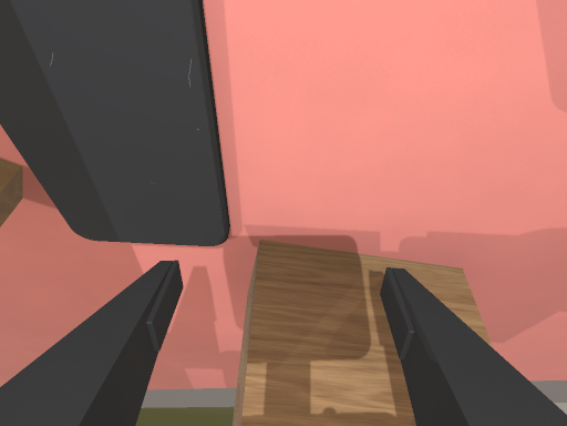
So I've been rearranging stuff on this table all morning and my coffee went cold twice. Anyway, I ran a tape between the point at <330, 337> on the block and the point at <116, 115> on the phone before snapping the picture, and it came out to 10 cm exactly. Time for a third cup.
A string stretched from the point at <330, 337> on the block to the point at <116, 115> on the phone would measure 10 cm.
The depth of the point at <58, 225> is 14.2 cm.
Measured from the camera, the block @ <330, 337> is 12.2 cm away.
